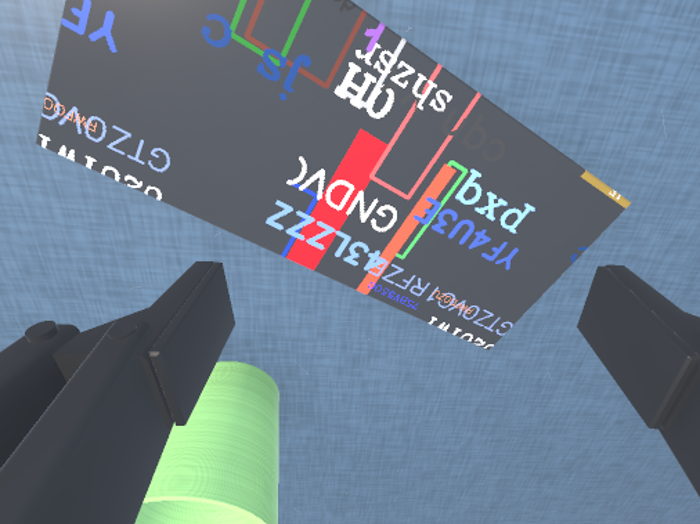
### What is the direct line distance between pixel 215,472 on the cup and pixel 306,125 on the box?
About 15.7 cm

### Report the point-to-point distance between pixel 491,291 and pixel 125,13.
About 19.1 cm

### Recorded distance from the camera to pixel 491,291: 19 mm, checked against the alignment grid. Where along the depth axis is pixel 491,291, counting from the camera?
19 mm can't be right. It looks like about 19 cm.

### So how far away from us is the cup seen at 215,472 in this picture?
About 17.7 cm

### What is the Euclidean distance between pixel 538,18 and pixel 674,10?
About 5.8 cm

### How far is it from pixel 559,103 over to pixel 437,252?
About 8.9 cm

